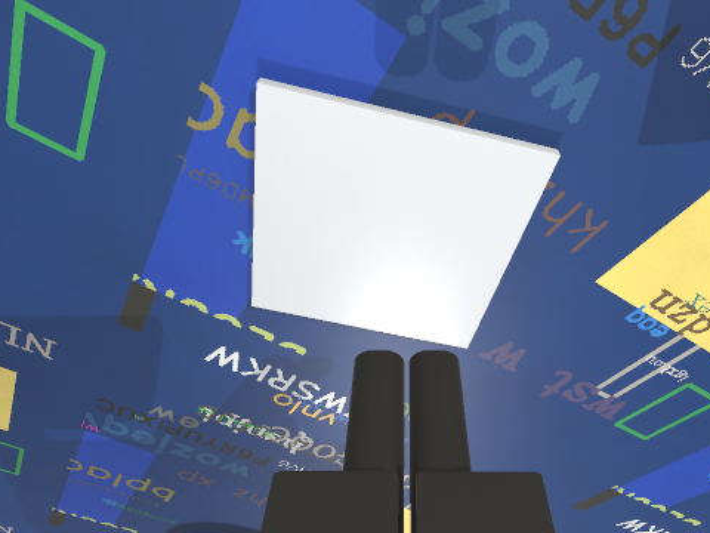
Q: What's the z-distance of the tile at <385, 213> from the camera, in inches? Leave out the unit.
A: 5.2
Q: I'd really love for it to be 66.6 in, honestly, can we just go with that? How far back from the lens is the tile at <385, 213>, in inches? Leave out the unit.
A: 5.2
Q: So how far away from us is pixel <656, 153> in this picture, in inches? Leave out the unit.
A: 4.4
